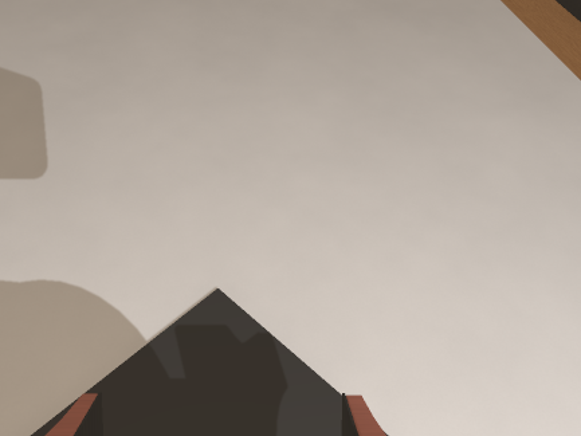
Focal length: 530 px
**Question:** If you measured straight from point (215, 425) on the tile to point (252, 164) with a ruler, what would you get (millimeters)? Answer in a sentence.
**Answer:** My estimate is 143 mm.

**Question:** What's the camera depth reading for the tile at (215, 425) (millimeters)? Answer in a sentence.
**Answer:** Its depth is about 188 mm.

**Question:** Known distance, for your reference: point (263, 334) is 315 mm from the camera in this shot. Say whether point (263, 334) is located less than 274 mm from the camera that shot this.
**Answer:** no

